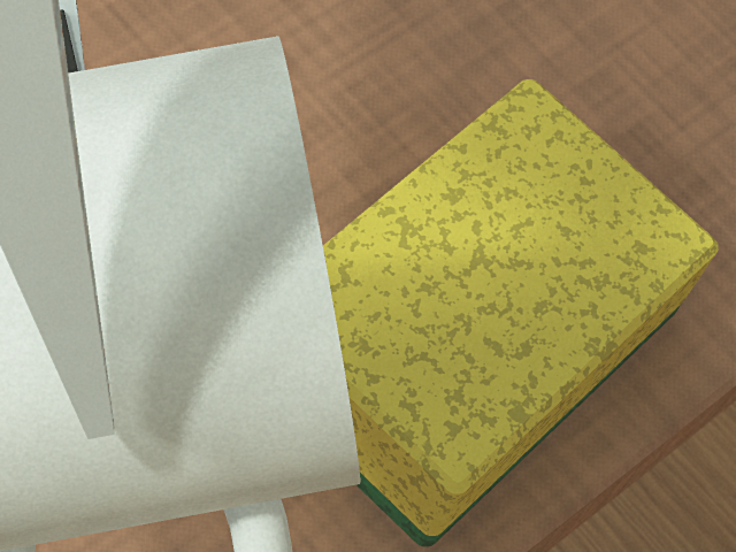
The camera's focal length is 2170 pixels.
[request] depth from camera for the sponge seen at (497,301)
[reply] Depth: 516 mm.
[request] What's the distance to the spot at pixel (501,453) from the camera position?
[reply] Close to 498 mm.
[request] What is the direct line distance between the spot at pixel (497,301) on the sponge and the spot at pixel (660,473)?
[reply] It comes to 840 mm.
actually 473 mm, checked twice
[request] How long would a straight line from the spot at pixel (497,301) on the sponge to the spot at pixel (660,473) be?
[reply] Straight line: 473 mm.
